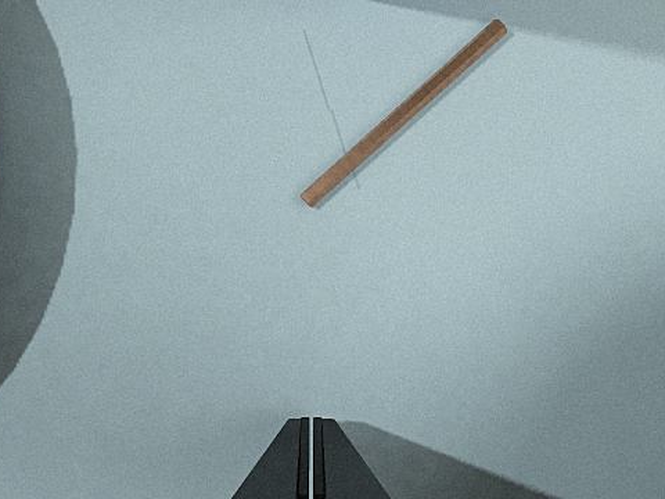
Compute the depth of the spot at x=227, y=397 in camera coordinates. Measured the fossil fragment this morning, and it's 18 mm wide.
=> 133 mm
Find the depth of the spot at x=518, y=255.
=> 123 mm
